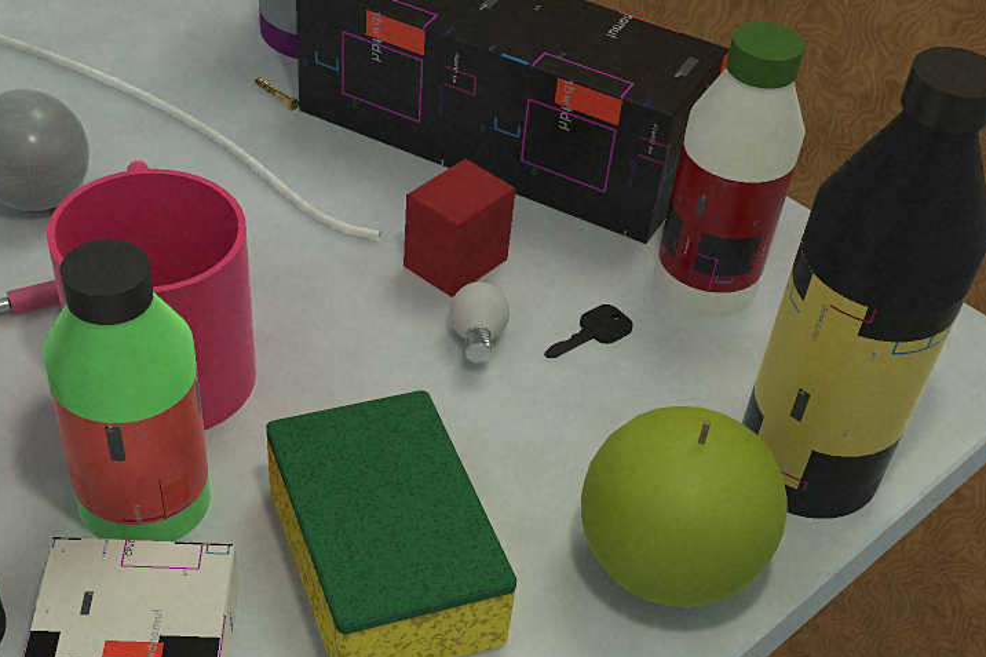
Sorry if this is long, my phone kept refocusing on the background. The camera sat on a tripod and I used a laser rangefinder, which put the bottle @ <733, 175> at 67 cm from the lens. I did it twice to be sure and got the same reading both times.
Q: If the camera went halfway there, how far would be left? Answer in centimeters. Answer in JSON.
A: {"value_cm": 33.5}
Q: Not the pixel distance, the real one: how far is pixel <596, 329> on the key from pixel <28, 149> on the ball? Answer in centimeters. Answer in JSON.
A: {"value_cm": 31.8}
